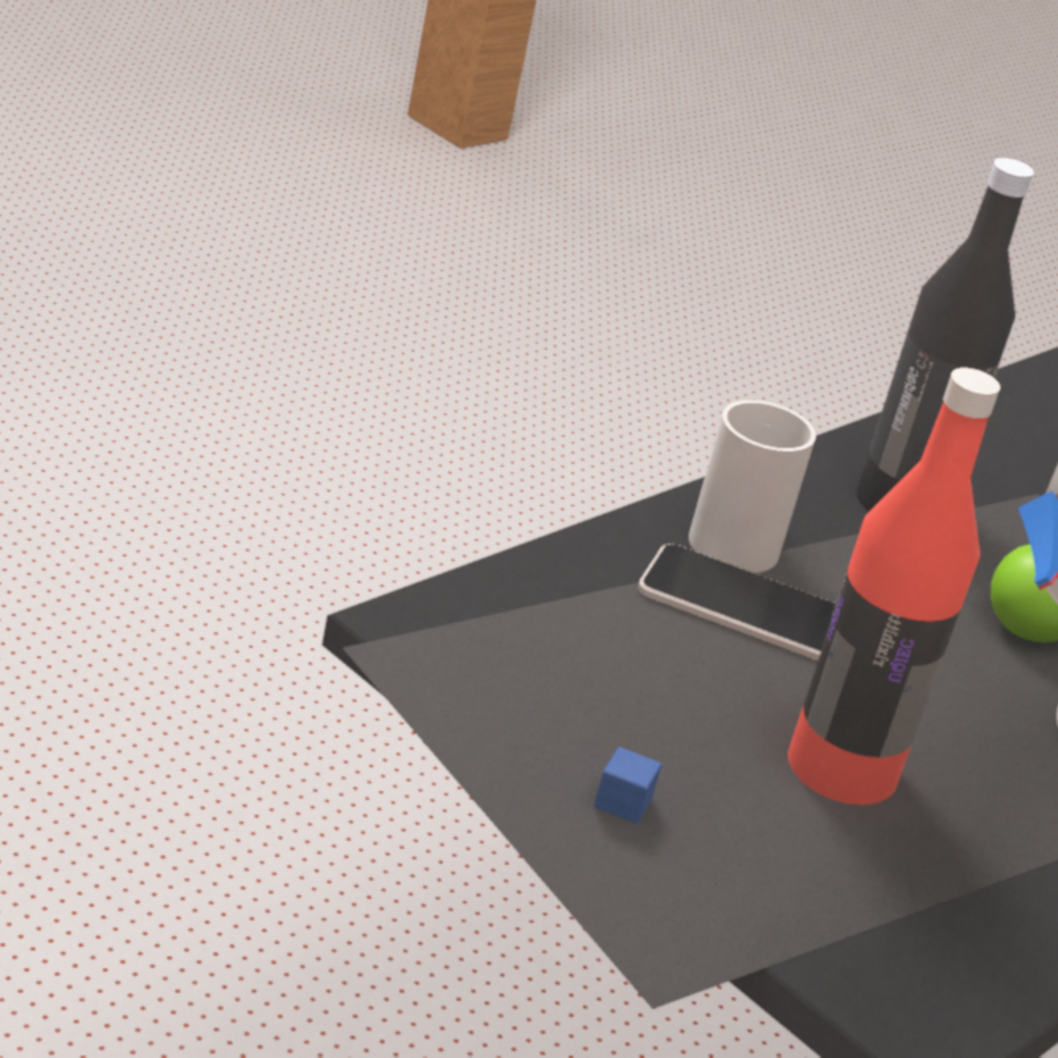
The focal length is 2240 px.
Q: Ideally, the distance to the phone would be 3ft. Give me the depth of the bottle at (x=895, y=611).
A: Roughly 5ft.
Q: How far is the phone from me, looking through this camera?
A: Roughly 5ft.
